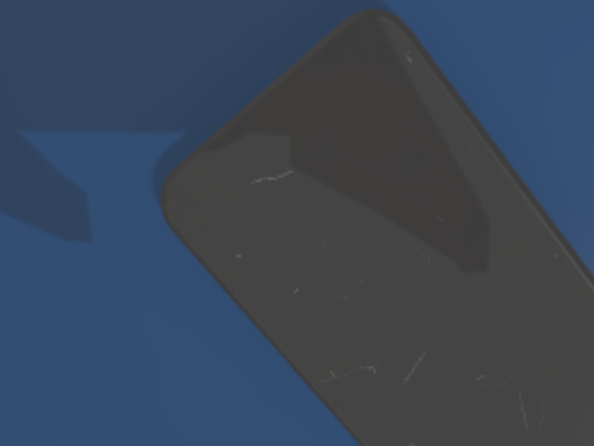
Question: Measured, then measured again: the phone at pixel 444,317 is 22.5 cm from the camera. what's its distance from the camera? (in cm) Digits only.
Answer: 22.5

